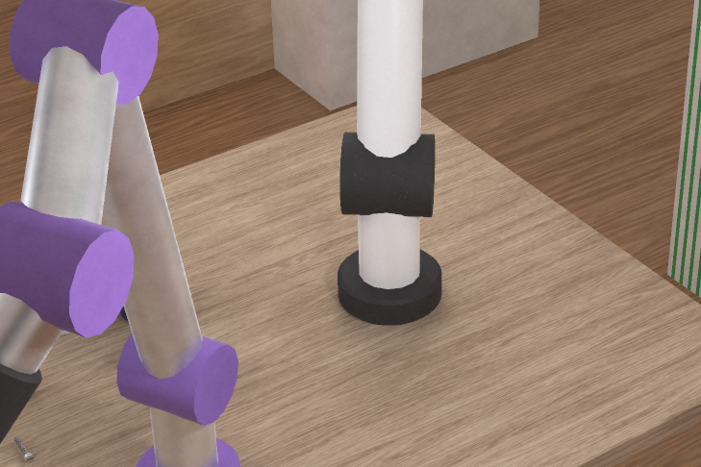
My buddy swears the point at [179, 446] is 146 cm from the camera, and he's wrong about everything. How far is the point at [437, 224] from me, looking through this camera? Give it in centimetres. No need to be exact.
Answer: about 206 cm
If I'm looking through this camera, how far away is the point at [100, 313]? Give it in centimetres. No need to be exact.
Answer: about 120 cm
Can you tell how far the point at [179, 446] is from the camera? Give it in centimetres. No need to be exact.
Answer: about 161 cm
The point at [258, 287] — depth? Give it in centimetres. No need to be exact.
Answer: about 196 cm
